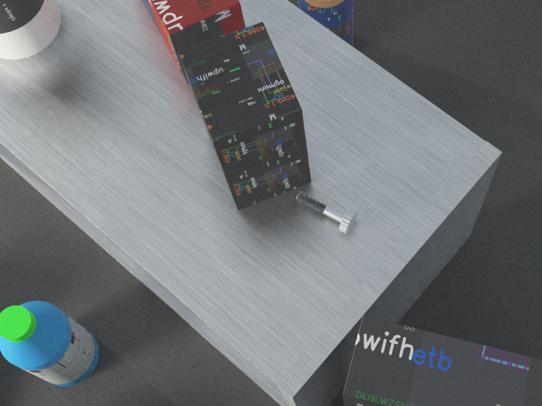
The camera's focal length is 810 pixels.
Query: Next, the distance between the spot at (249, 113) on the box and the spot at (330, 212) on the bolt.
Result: Around 12.9 centimetres.
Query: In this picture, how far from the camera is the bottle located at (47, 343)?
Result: Around 72.7 centimetres.
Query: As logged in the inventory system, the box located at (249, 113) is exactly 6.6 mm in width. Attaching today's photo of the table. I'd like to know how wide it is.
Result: Roughly 6.6 centimetres. The 6.6 mm figure must have the wrong number or unit.
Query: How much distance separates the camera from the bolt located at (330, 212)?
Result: Around 65.4 centimetres.
